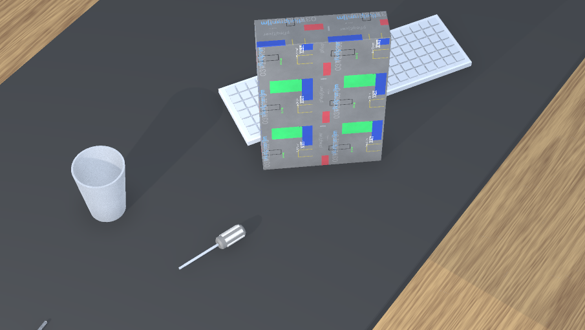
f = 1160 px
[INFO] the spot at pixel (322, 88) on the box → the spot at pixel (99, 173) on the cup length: 0.39 m.
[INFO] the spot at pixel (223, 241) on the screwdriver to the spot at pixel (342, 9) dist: 0.56 m.
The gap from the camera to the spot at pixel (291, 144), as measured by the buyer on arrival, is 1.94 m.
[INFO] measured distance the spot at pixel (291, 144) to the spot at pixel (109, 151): 0.3 m.
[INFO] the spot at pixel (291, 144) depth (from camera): 1.94 m.
